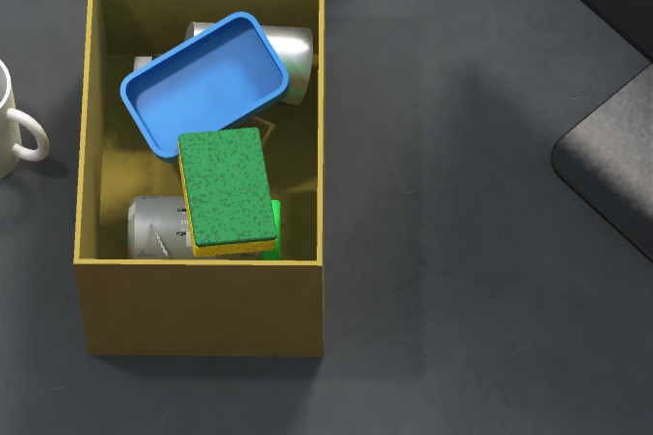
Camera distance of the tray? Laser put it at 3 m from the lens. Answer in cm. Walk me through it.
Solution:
Depth = 300.0 cm (from the question)
No estimate is needed, so the answer is 300.0 cm.
